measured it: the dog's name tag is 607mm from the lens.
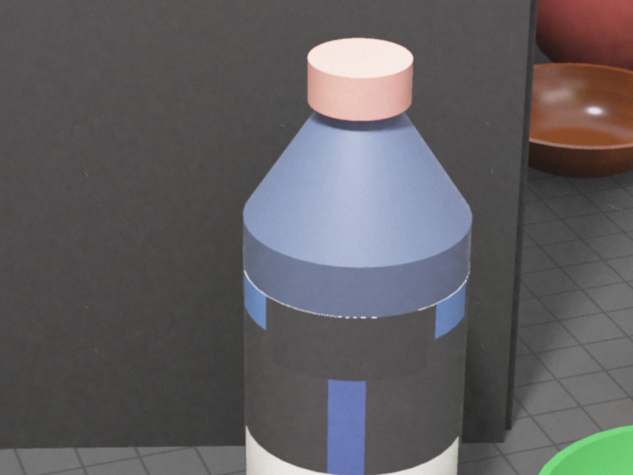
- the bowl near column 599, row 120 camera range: 917mm
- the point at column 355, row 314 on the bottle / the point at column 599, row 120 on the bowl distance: 381mm
